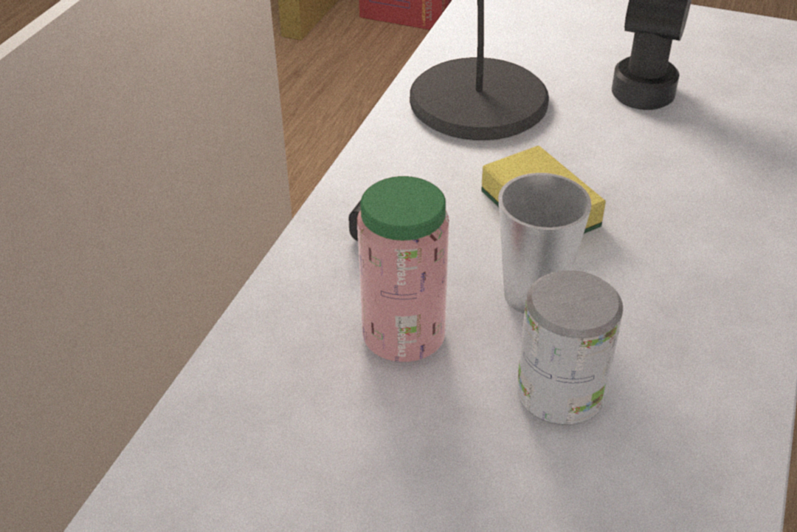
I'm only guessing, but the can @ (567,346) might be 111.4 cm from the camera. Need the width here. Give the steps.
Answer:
Depth ~ 75.9 cm
Endpoints: (522, 339), (613, 355)
Size in the image = sqrt((613 - 522)**2 + (355 - 339)**2) = 92 px
Focal length ~ 980 px
Physical size = depth * size in the image / focal length = 75.9 * 92 / 980 = 7.1 cm
